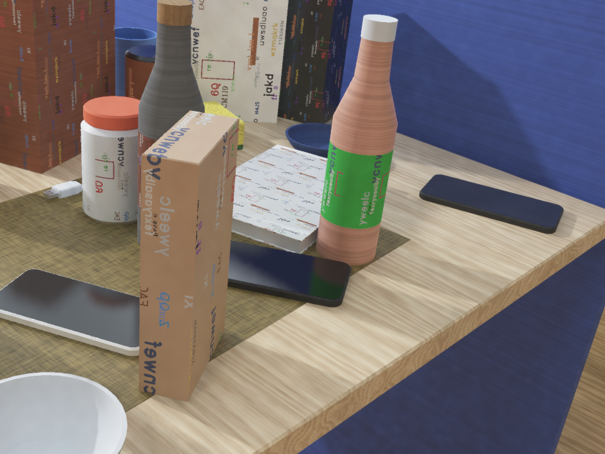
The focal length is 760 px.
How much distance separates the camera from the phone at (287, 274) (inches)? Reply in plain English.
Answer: The camera is 27.4 in from the phone at (287, 274).
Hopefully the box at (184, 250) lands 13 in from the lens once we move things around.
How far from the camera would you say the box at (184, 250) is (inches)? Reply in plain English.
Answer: The camera is 19 in from the box at (184, 250).
